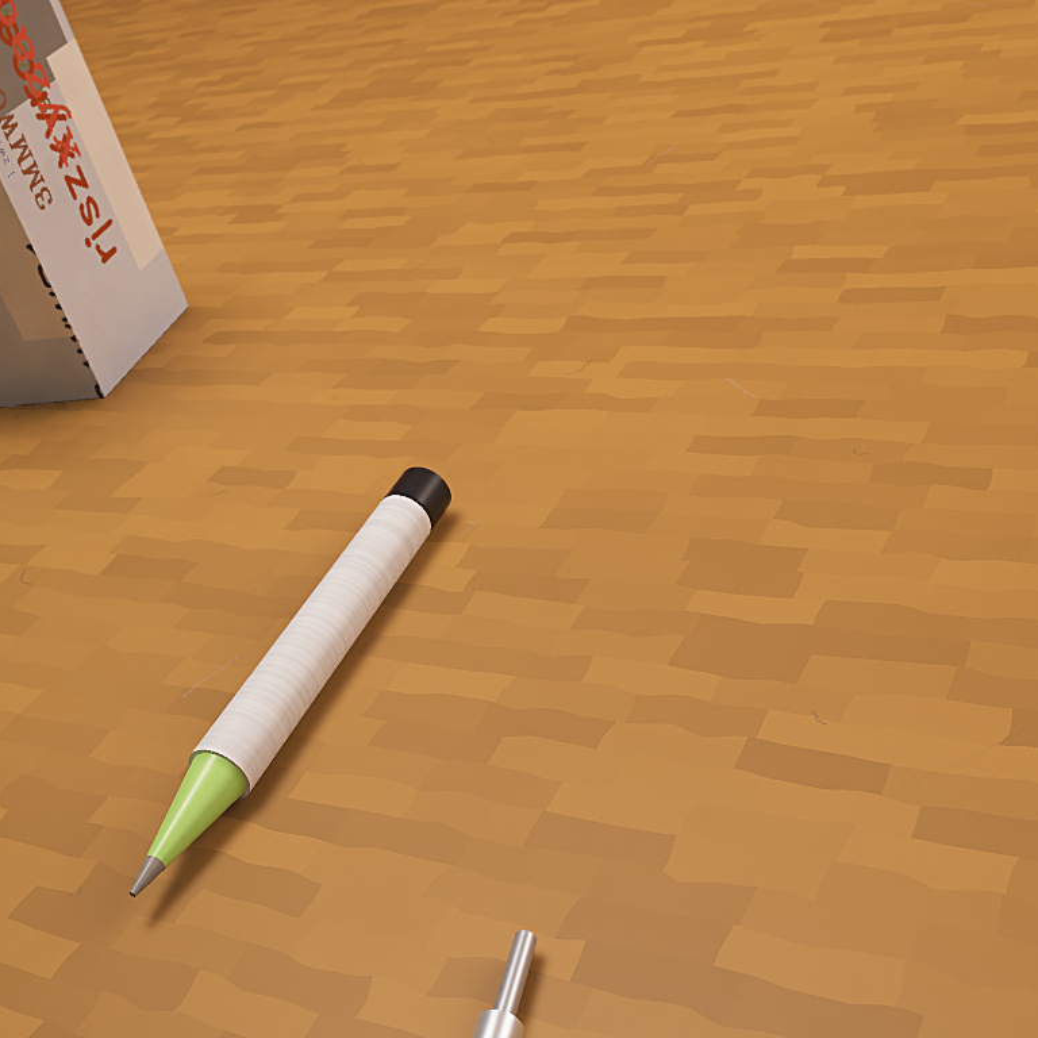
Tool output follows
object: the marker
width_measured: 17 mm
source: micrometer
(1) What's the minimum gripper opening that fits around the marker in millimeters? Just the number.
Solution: 17
